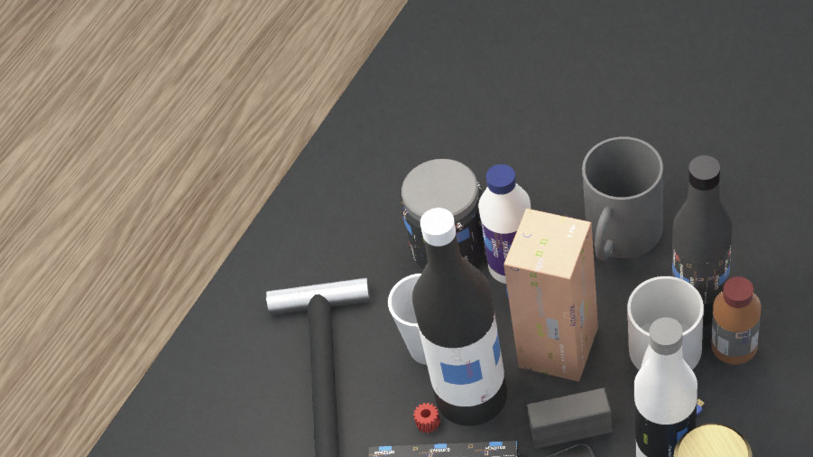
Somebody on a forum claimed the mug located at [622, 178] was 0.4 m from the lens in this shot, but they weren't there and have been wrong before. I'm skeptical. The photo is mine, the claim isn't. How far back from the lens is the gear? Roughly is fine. 1.6 m
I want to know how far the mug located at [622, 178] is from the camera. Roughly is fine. 1.8 m
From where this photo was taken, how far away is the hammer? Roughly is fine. 1.6 m
